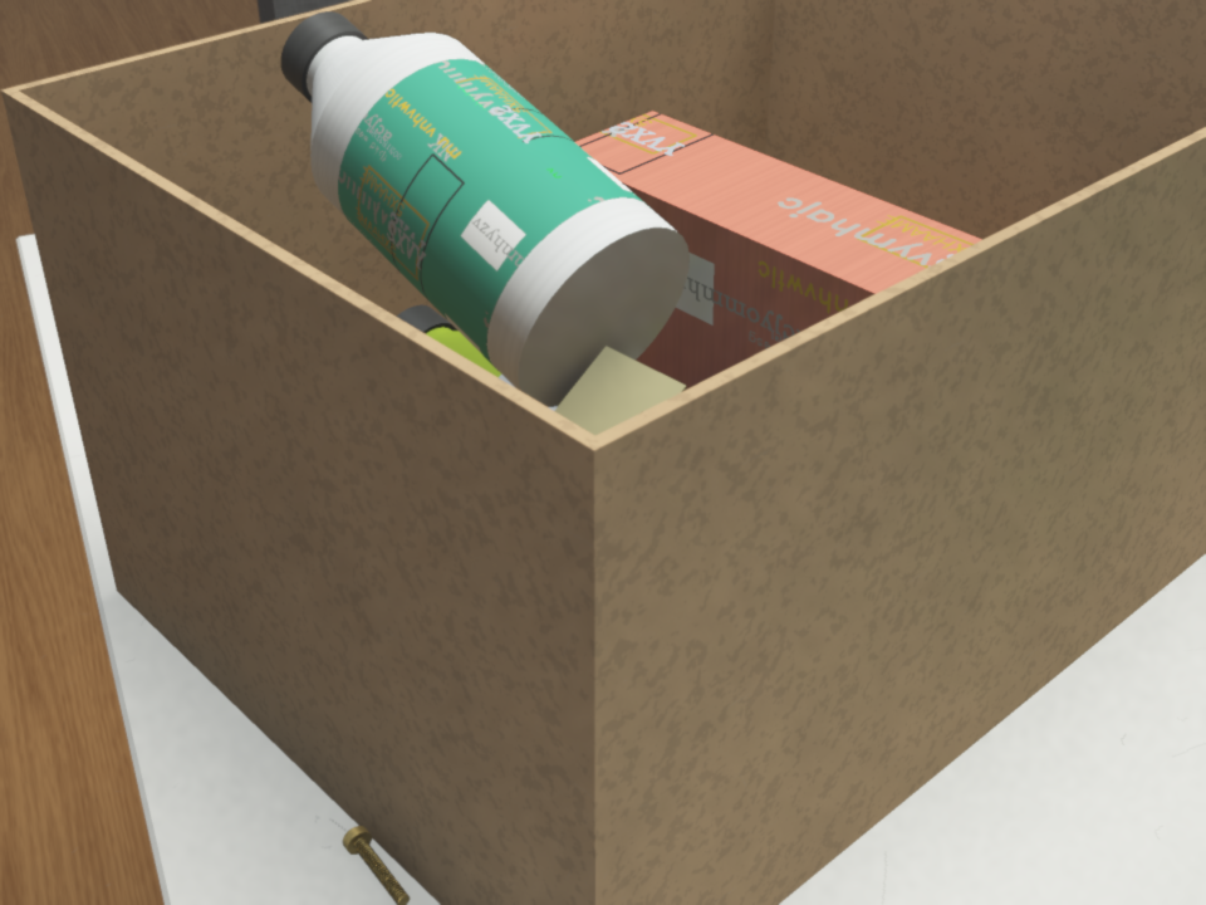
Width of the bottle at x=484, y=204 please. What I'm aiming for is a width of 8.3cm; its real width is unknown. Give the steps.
Distance ≈ 47.2 cm
Opposite edges: (398, 270), (538, 112)
Span in the image = √((538 - 398)² + (270 - 112)²) = 211 px
Focal length ≈ 1500 px
Physical span = distance · span in the image / focal length = 47.2 · 211 / 1500 = 6.6 cm
